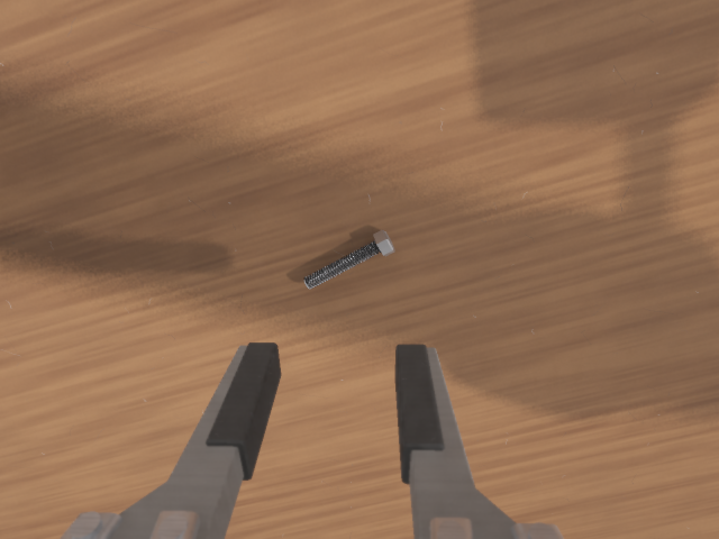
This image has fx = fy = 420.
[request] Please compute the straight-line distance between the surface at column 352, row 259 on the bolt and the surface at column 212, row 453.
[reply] 9.4 centimeters.
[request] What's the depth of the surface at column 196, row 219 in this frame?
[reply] 16.6 centimeters.
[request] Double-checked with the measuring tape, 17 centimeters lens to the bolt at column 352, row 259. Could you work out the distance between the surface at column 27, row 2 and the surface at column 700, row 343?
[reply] 30.4 centimeters.
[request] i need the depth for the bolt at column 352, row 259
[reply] 17 centimeters.
